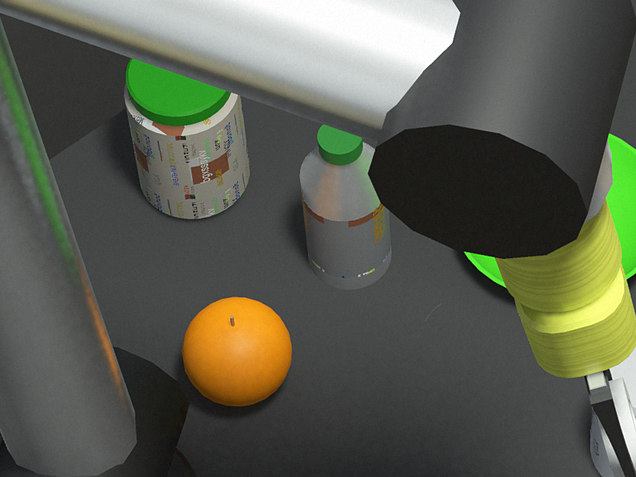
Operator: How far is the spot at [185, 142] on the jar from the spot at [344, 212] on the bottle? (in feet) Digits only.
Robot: 0.4
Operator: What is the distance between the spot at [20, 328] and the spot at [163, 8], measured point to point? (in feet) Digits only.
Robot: 1.2
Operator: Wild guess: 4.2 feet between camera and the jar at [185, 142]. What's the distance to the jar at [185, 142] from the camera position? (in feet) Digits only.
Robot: 6.9
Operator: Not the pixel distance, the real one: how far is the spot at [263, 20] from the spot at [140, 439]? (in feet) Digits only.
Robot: 1.7
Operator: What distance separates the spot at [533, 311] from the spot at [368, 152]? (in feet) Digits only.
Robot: 1.6
